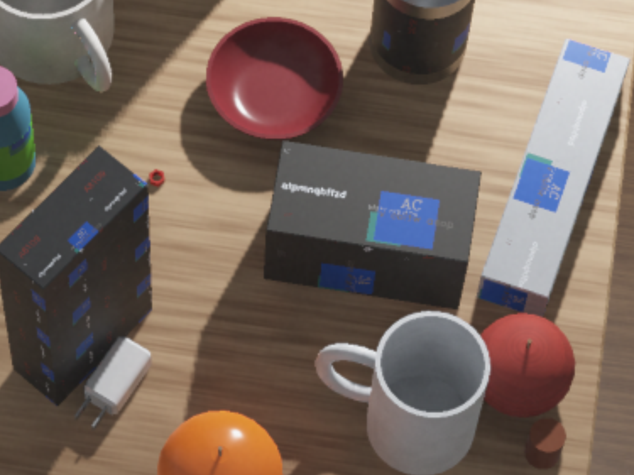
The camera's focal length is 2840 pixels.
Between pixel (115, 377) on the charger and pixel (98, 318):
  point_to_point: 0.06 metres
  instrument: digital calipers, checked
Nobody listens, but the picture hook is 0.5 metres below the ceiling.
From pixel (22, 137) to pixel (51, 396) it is 0.18 metres.
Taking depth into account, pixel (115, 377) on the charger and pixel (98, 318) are 0.06 metres apart.
